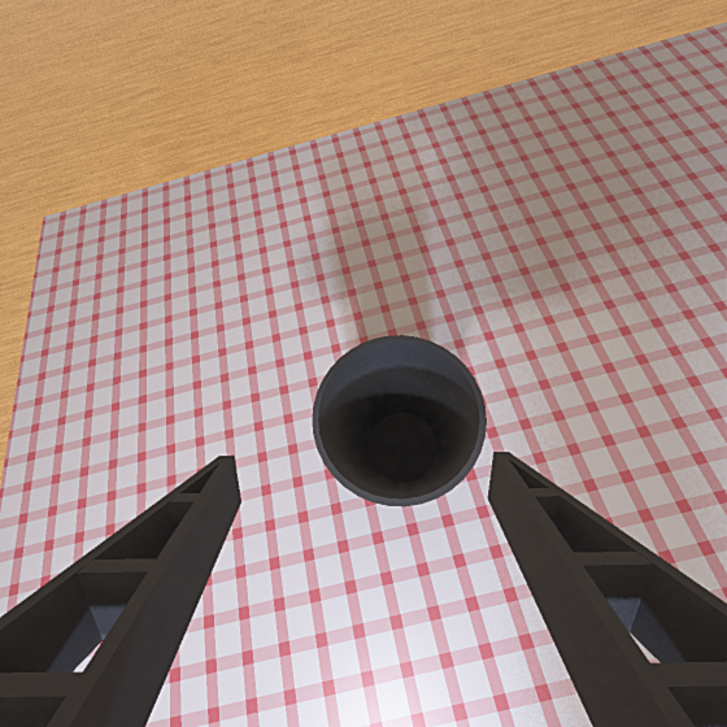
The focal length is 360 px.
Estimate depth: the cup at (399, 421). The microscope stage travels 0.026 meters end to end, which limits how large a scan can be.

The depth is 0.264 meters.

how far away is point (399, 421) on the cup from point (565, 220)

approx 0.233 meters

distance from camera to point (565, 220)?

It's roughly 0.314 meters from the lens.

